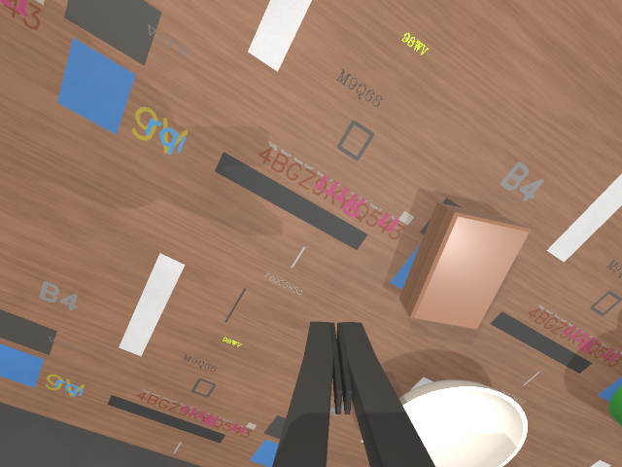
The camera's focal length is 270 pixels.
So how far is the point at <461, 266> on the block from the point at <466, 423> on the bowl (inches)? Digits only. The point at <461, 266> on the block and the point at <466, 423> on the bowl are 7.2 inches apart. 7.2
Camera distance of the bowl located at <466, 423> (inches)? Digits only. 9.8
